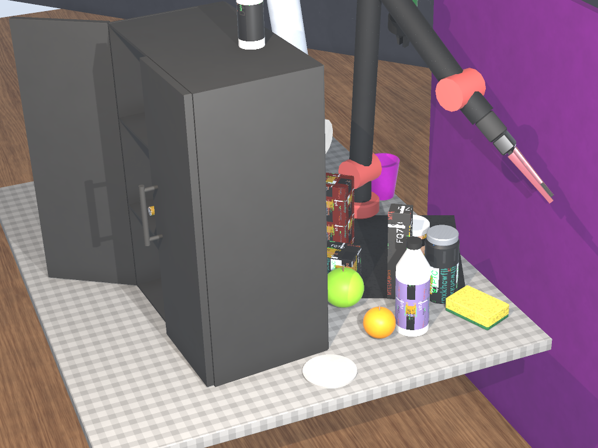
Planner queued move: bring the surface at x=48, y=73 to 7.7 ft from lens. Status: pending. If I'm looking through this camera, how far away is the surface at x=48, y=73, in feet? 7.4 ft
